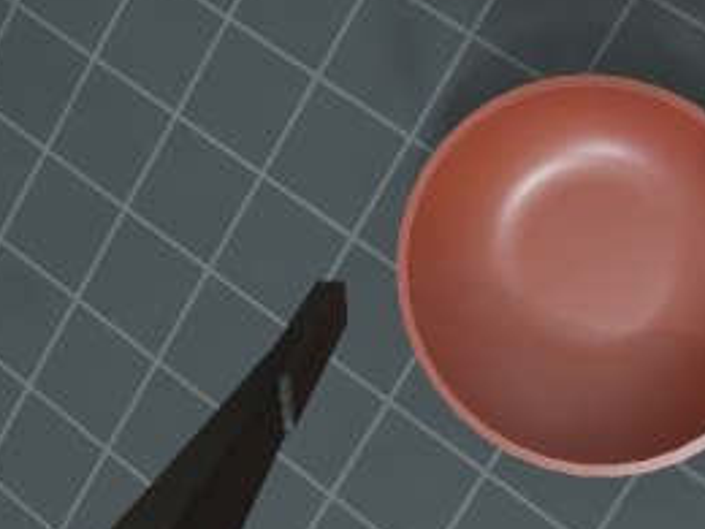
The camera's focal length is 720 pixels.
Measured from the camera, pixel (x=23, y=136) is 12 in away.
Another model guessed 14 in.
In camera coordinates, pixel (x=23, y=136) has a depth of 12 in.
